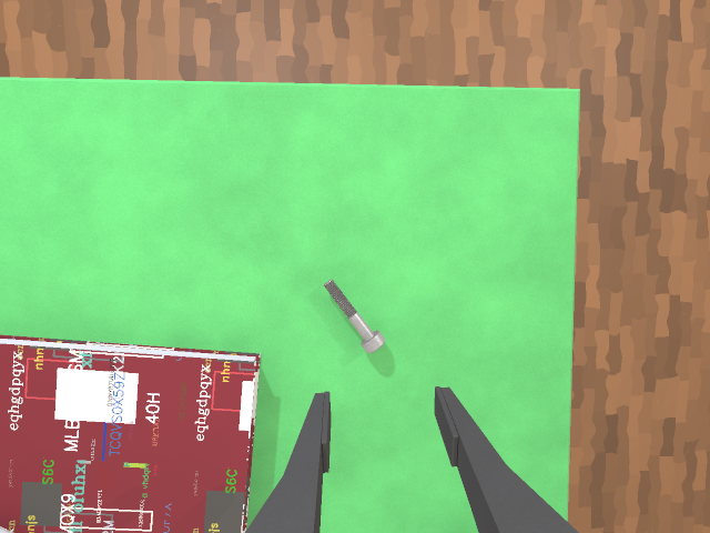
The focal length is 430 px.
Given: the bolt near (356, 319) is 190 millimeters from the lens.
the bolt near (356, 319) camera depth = 190 millimeters
